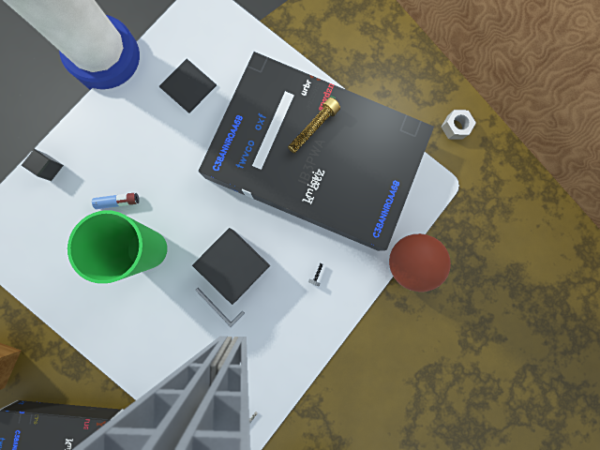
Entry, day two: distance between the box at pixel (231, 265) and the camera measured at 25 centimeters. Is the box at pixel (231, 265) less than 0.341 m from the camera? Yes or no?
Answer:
Yes
